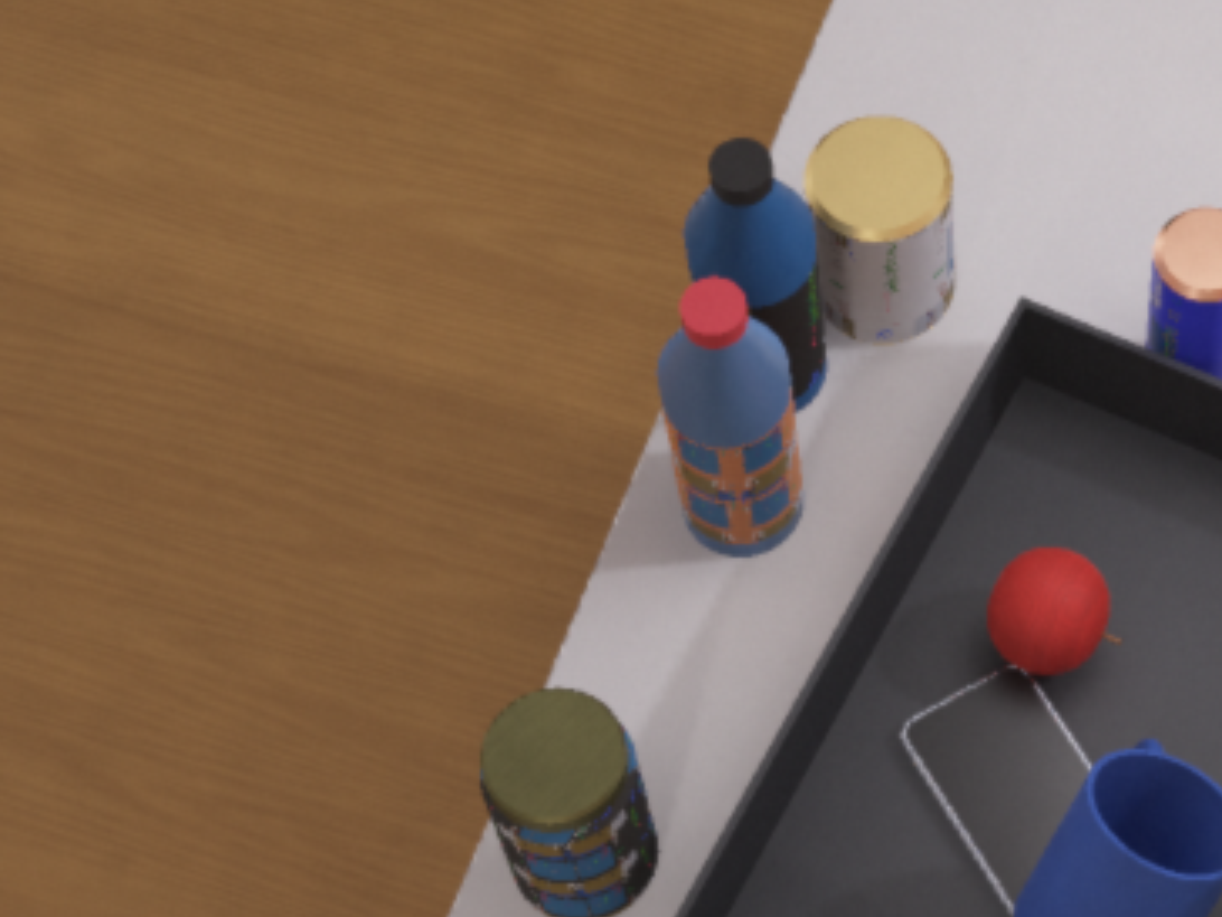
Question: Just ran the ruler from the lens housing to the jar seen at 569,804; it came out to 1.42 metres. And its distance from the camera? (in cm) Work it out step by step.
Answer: Depth ≈ 142.0 cm (from the question)
So the depth is 142.0 cm.
